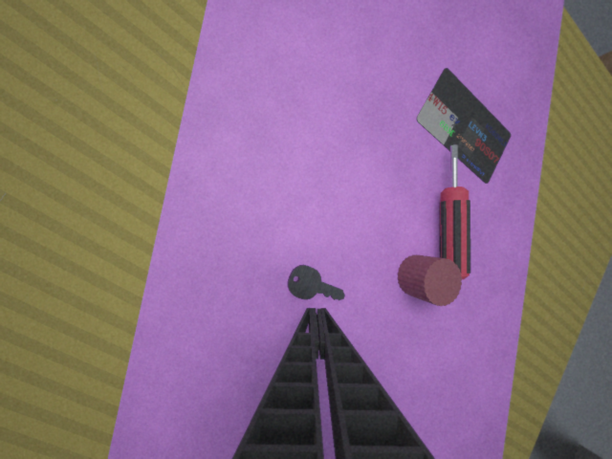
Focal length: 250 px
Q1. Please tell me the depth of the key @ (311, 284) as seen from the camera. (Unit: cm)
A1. ~15.8 cm

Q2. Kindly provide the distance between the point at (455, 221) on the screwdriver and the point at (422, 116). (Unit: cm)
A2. ~8.3 cm

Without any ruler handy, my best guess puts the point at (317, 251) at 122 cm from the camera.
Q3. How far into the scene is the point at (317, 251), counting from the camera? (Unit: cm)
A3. ~16.4 cm

